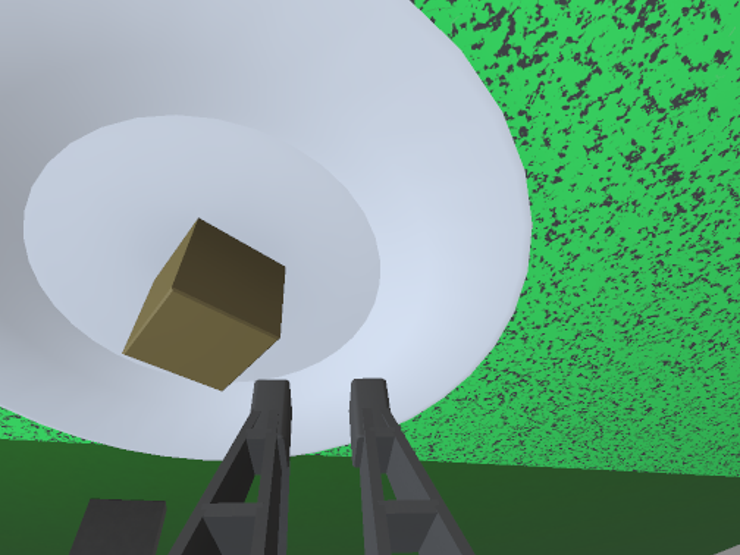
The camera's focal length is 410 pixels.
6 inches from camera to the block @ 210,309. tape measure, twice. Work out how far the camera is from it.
6 inches
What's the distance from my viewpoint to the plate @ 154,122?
6 inches
